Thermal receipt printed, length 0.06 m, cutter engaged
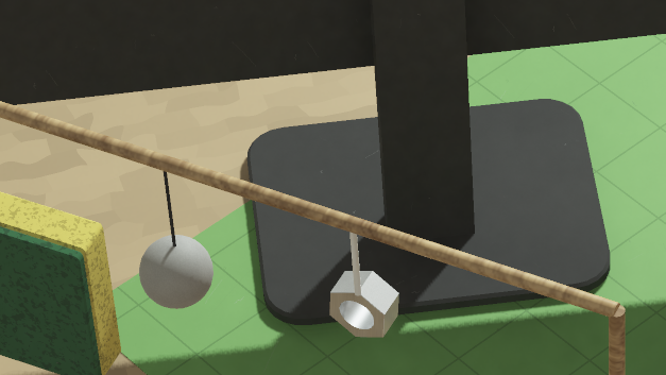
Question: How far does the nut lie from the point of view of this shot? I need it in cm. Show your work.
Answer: Actual size ≈ 3.6 cm
Endpoints: (337, 281), (390, 325)
Size in pixels = √((390 − 337)² + (325 − 281)²) = 69 px
Focal length ≈ 3800 px
Depth = focal length × actual size ÷ size in pixels = 3800 × 3.6 ÷ 69 = 198.3 cm
